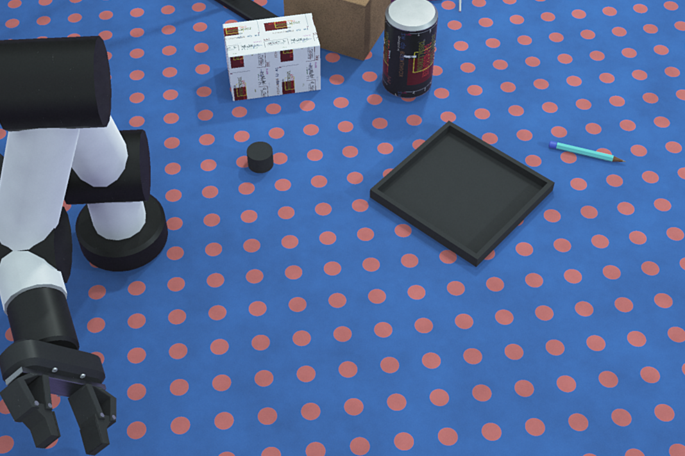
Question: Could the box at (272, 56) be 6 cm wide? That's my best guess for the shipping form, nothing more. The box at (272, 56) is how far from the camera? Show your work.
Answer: Real size ≈ 11.9 cm
Endpoints: (227, 62), (319, 51)
Apparent size = √((319 - 227)² + (62 - 51)²) = 93 px
Focal length ≈ 1020 px
Distance = focal length · real size / apparent size = 1020 · 11.9 / 93 = 130.5 cm
